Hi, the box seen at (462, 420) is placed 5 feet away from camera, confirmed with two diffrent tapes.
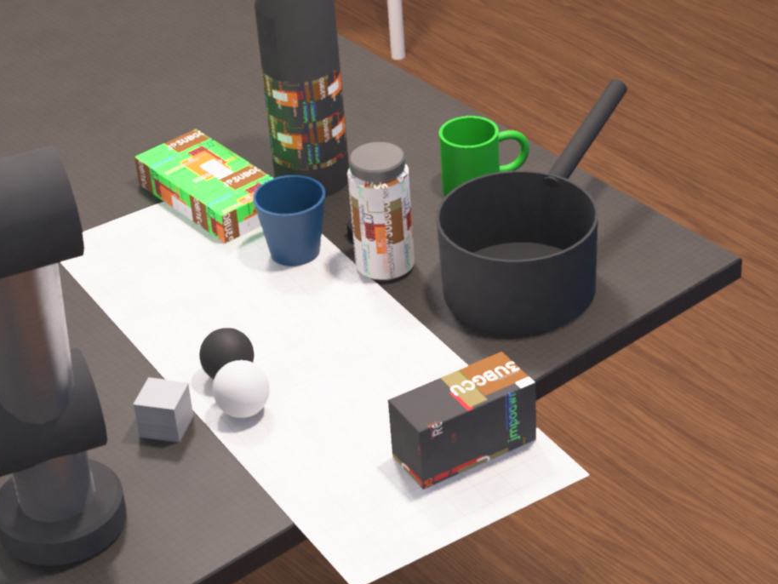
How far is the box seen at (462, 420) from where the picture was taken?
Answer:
That's given as 5 feet.
